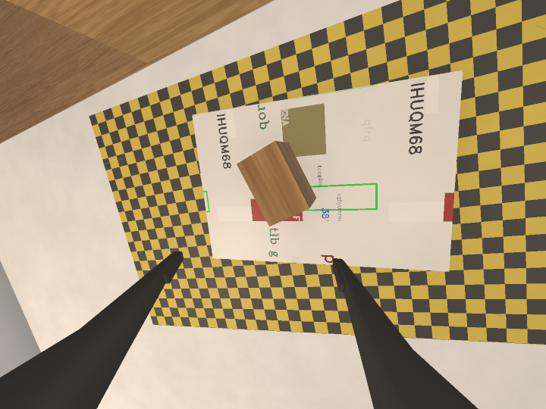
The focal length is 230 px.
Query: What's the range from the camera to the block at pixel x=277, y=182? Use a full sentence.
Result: The depth of the block at pixel x=277, y=182 is 17.2 centimeters.
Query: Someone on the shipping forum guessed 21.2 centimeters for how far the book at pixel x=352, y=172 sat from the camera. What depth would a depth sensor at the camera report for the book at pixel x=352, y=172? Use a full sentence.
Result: The book at pixel x=352, y=172 is at a depth of 19.4 centimeters.
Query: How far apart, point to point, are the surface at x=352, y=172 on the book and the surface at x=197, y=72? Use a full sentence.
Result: The surface at x=352, y=172 on the book and the surface at x=197, y=72 are 17.5 centimeters apart.
